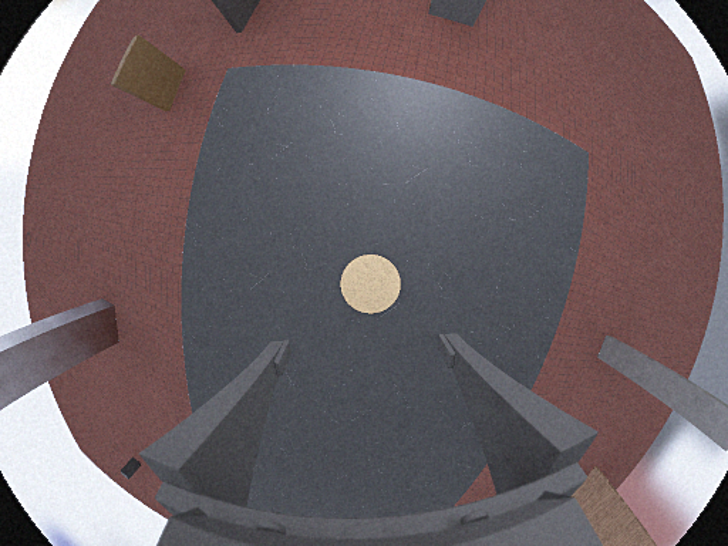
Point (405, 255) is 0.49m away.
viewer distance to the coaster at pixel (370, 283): 0.496m
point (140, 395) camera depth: 1.563m
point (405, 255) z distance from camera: 0.49m
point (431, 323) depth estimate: 0.511m
